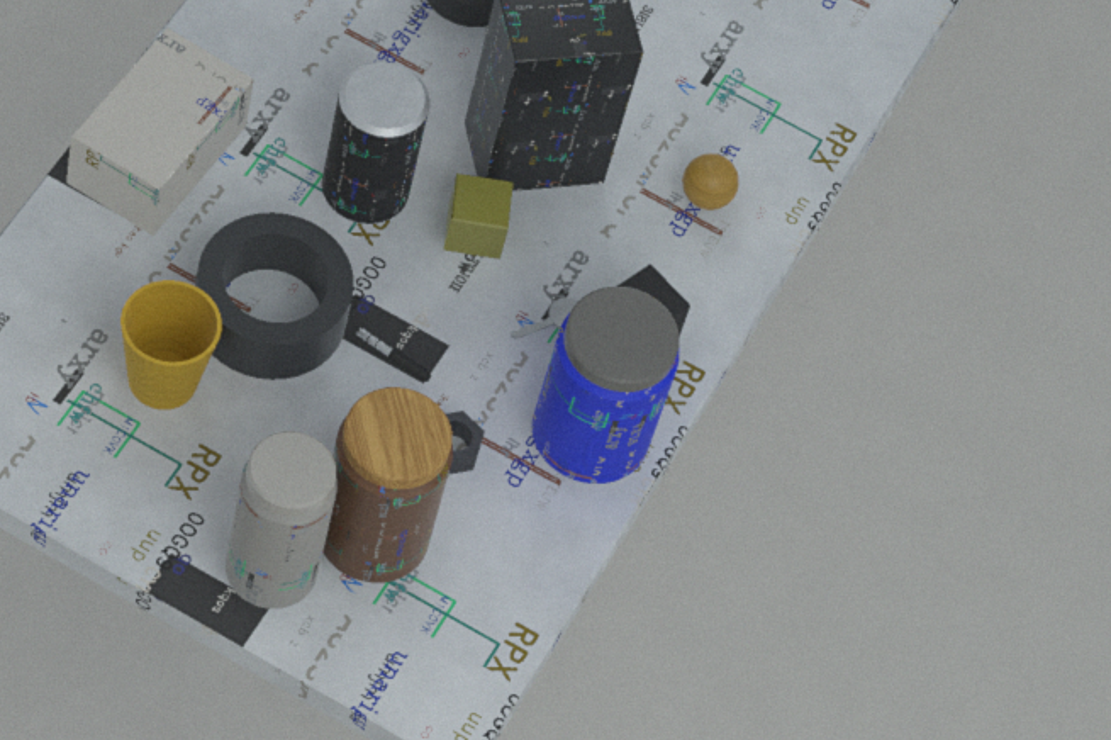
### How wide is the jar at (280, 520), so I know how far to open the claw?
6cm

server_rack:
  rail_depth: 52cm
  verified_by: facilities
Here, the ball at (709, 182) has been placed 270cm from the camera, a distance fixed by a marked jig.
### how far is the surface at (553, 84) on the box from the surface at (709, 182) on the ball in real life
16cm

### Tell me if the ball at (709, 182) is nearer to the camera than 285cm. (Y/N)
Y

